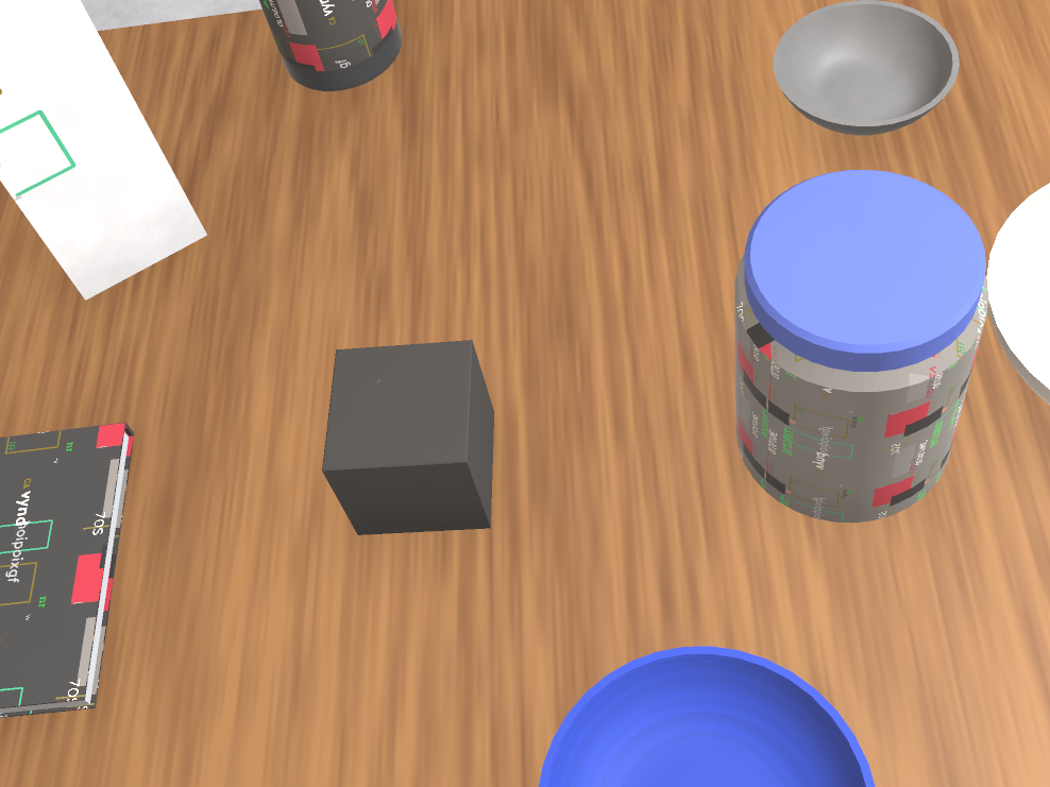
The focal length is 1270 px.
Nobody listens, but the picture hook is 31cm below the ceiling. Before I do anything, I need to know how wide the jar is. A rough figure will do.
8cm

